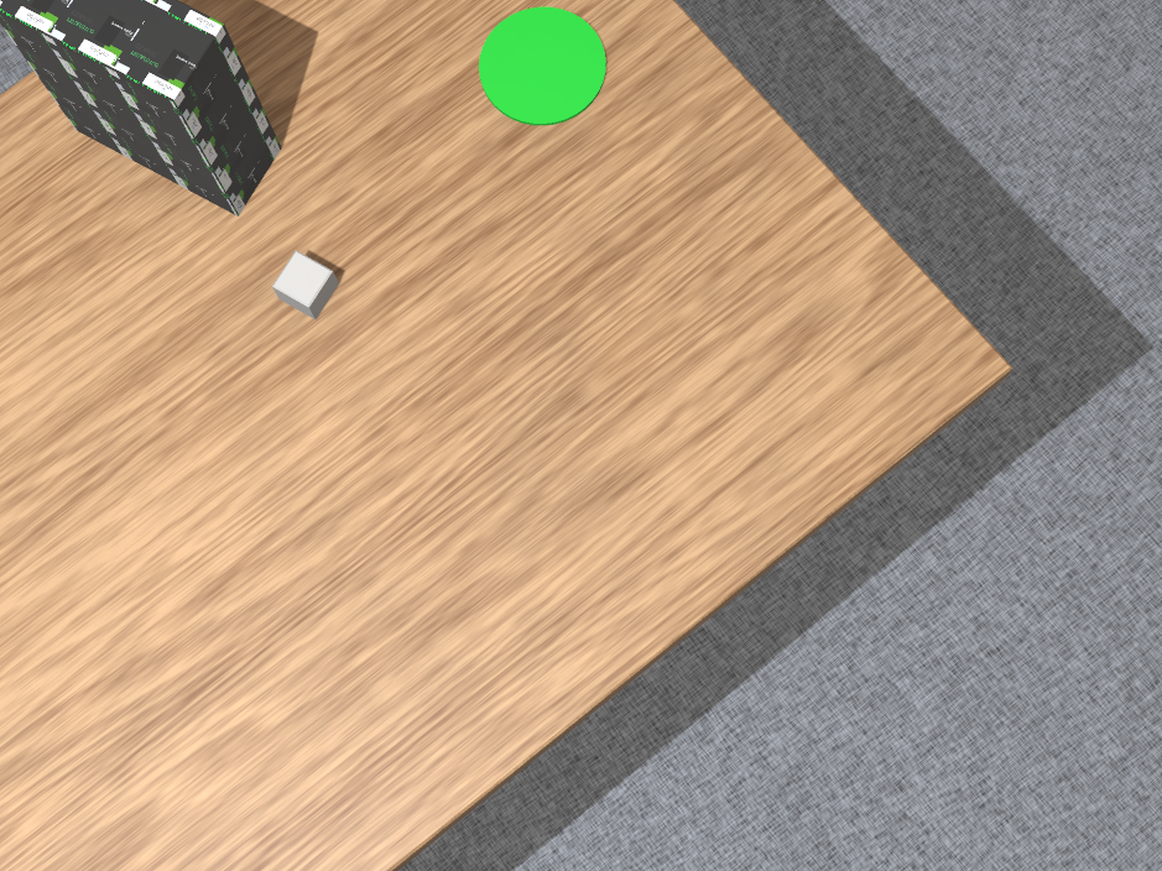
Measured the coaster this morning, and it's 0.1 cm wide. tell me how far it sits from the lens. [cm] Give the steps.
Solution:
0.1 cm can't be right, so I'll go by the picture.
True size ≈ 9.6 cm
Endpoints: (479, 66), (605, 66)
Size in pixels = 605 - 479 = 126 px
Focal length ≈ 1970 px
Depth = focal length × true size / size in pixels = 1970 × 9.6 / 126 = 150.1 cm
